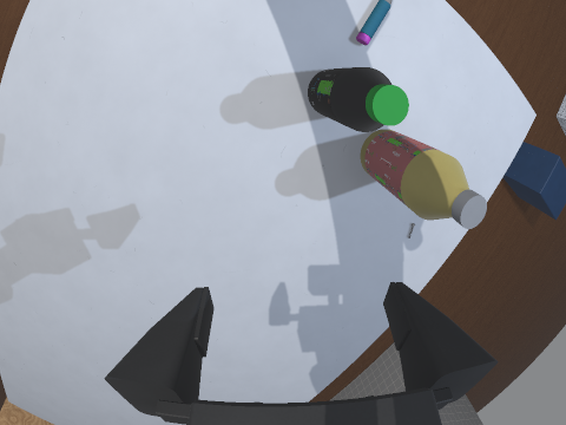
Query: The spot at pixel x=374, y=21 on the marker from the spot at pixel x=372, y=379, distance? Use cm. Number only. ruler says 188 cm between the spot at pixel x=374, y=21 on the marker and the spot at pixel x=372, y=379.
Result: 188
